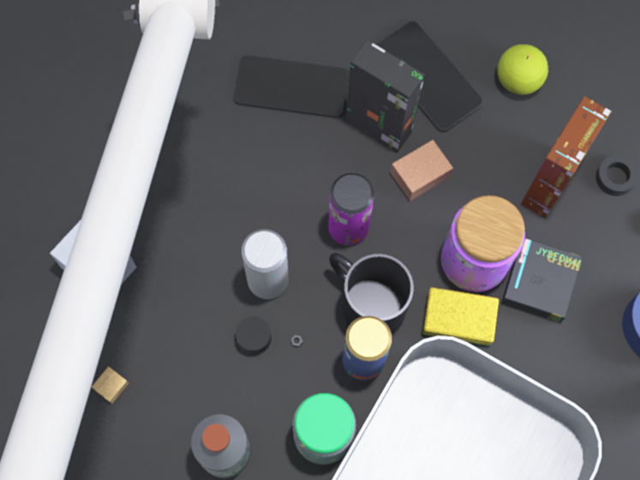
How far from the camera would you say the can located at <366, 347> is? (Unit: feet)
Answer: 4.1ft
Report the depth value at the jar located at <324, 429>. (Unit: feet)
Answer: 4.1ft
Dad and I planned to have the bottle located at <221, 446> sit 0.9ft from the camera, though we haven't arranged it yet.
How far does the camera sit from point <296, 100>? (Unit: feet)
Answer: 4.8ft
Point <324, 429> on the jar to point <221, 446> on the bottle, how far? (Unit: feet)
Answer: 0.4ft
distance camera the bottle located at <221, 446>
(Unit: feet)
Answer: 4ft
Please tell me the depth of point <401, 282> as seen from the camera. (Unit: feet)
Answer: 4.5ft
